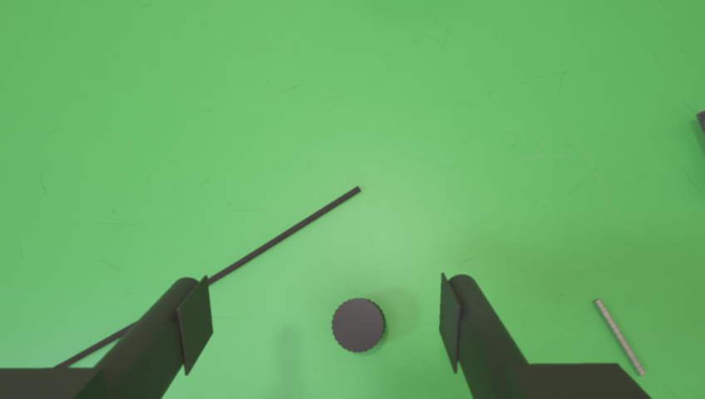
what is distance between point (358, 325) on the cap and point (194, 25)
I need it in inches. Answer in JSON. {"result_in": 8.5}
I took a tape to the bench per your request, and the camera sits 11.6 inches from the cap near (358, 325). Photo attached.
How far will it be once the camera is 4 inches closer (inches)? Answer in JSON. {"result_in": 7.6}
